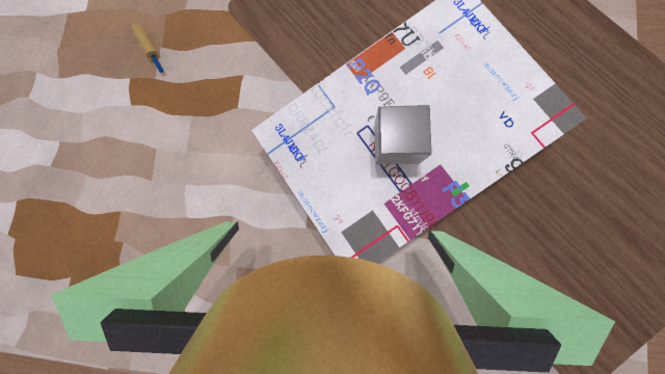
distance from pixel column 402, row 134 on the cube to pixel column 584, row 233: 163mm
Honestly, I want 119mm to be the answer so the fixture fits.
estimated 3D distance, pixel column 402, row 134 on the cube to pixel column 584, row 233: 163mm
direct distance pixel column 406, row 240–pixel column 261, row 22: 221mm
